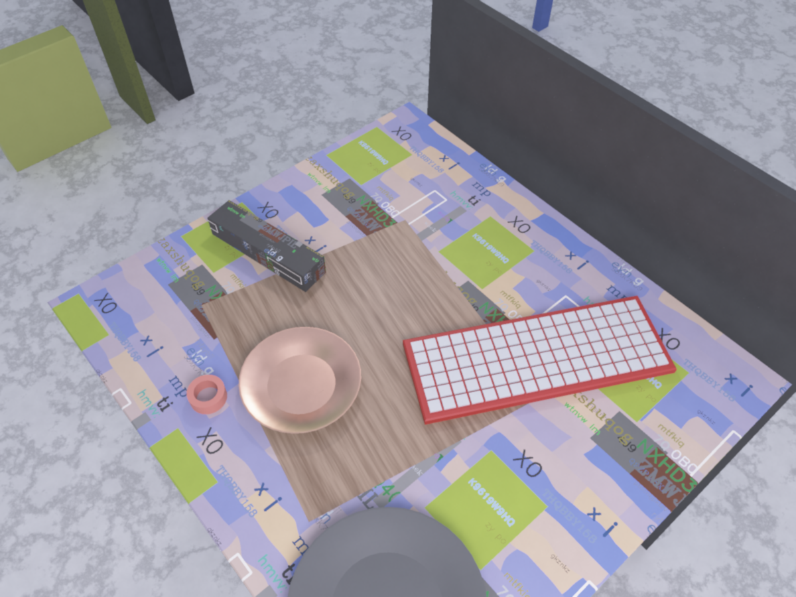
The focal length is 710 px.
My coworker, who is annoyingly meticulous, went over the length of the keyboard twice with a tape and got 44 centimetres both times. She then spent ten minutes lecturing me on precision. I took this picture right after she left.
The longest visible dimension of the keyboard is 44 centimetres.
